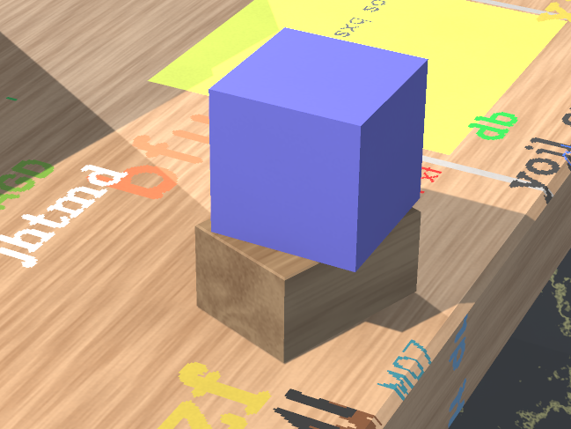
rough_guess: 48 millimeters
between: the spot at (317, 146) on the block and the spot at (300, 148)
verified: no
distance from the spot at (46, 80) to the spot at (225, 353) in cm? roughly 13.1 centimetres
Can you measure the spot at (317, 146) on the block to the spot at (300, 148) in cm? I get 0.4 centimetres.
